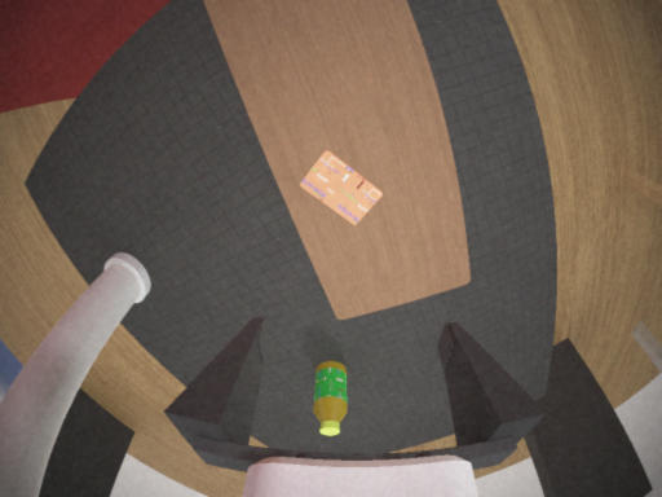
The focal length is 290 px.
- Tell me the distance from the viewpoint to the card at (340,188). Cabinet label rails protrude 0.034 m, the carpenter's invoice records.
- 0.34 m.
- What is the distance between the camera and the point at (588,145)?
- 0.838 m.
